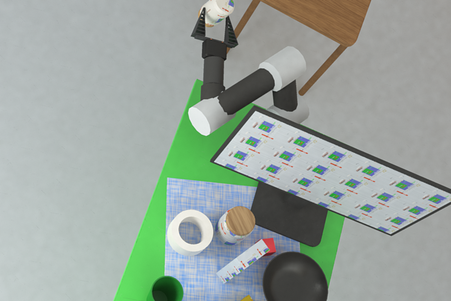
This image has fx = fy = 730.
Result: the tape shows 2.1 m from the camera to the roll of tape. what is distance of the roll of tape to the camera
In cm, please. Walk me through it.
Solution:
Depth ≈ 210.0 cm (from the question)
So the depth is 210.0 cm.
